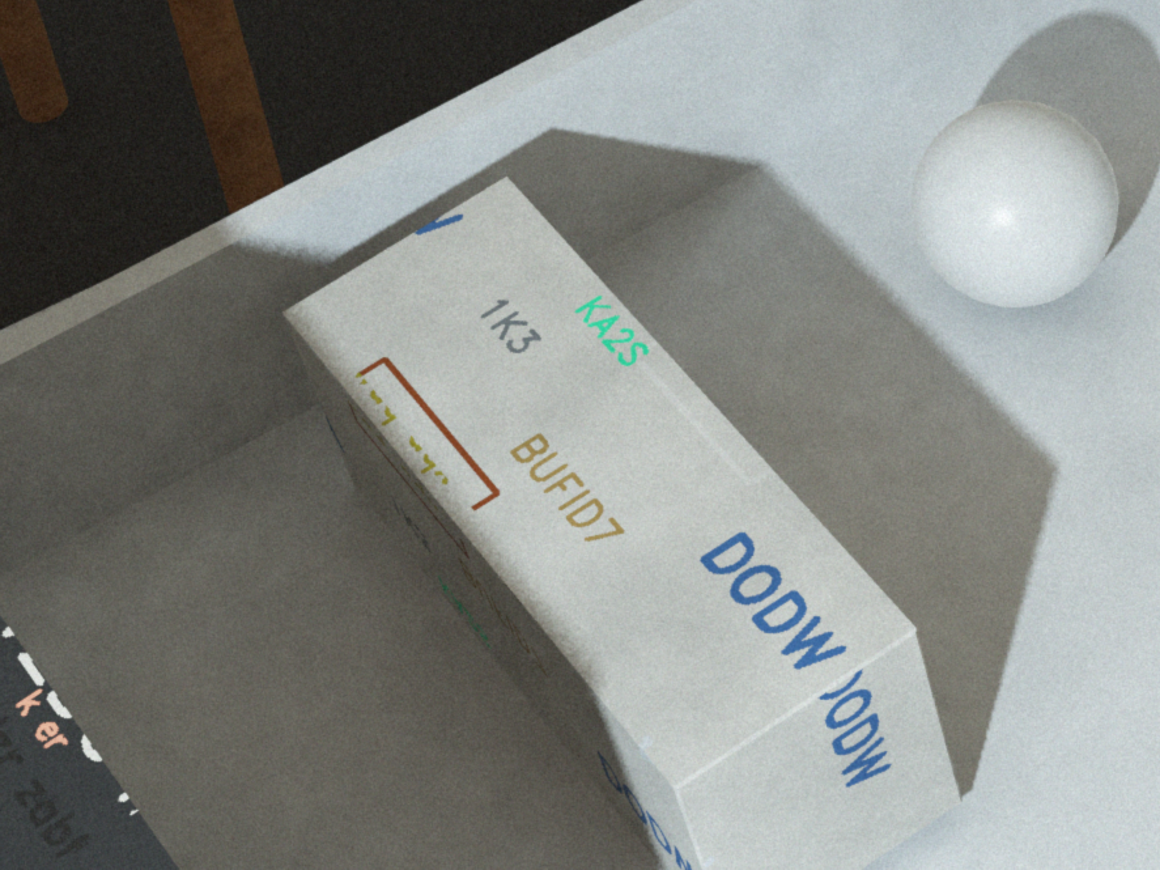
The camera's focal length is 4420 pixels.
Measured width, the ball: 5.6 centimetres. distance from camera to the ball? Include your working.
Actual size ≈ 5.6 cm (as stated)
Opposite edges: (941, 130), (1088, 276)
Size in pixels = √((1088 − 941)² + (276 − 130)²) = 207 px
Distance from the camera = focal length × actual size / size in pixels = 4420 × 5.6 / 207 = 119.6 cm
